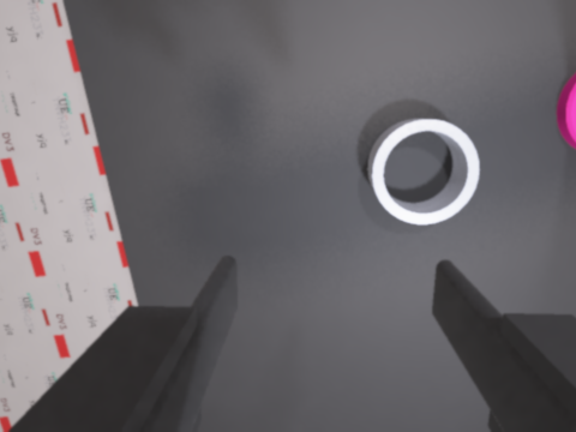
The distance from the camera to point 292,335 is 0.474 metres.
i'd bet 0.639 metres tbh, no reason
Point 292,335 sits 0.474 metres from the camera.
